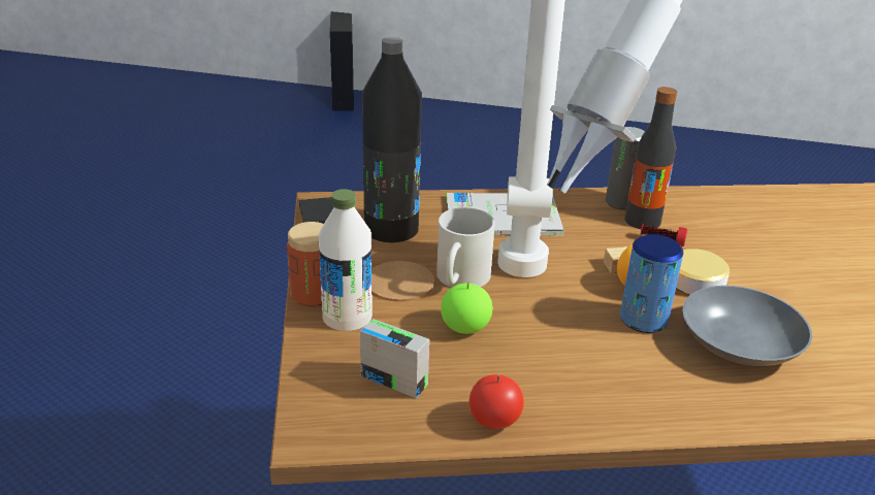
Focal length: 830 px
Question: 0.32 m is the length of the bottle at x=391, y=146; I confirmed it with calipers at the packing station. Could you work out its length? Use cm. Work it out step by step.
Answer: Actual span = 32.0 cm, as given
There's nothing to calculate: the length is 32.0 cm.
